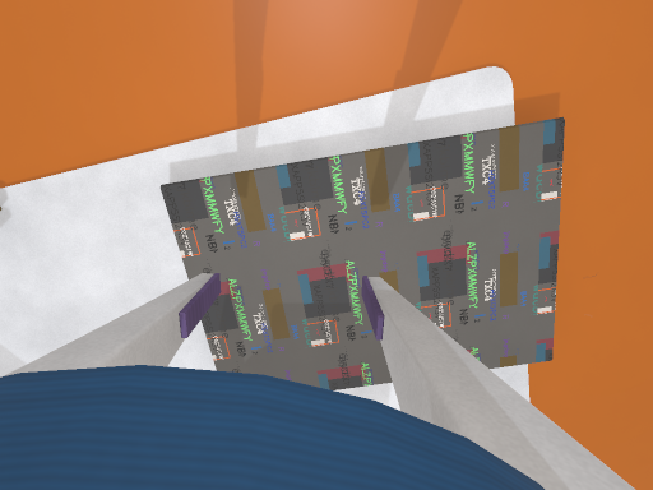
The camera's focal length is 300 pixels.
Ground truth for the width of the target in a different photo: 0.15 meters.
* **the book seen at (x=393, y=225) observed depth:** 0.16 meters
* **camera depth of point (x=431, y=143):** 0.15 meters
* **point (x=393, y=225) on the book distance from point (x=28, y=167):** 0.2 meters
